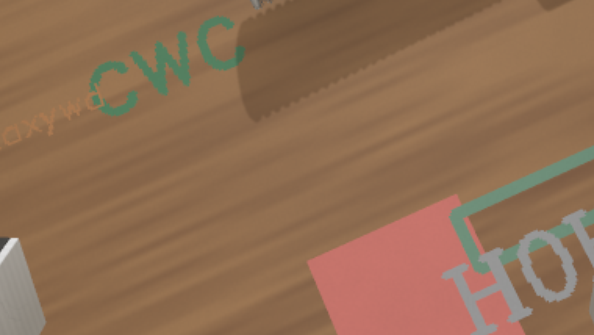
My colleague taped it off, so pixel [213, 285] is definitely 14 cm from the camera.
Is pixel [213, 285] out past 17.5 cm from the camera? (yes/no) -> no
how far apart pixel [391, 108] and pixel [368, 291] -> 3.8 cm
